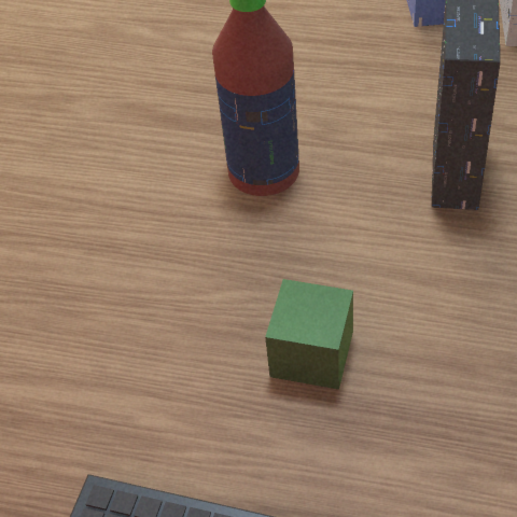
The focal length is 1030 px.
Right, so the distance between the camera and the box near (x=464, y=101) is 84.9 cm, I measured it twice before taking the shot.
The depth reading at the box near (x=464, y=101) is 84.9 cm.
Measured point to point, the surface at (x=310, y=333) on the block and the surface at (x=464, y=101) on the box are 23.3 cm apart.
